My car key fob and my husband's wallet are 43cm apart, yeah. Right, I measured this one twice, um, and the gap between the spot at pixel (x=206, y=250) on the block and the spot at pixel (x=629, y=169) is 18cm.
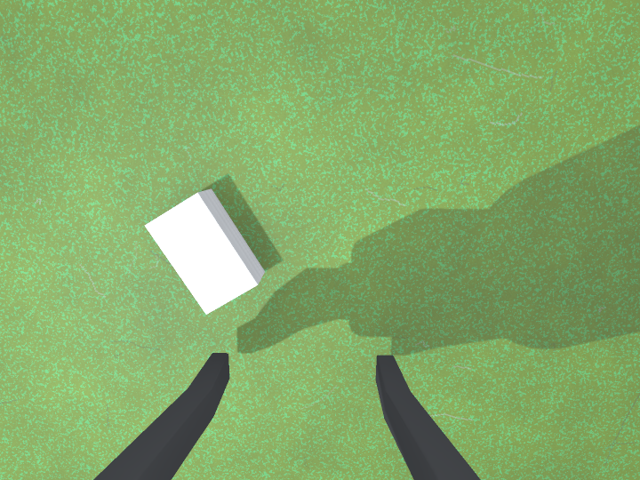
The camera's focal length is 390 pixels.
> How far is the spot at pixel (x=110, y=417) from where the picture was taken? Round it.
Roughly 19cm.
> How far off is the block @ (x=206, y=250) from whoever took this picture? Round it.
Roughly 15cm.
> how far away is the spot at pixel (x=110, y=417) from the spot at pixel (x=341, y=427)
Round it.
Roughly 11cm.
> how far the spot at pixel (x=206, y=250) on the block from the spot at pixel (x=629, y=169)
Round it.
18cm.
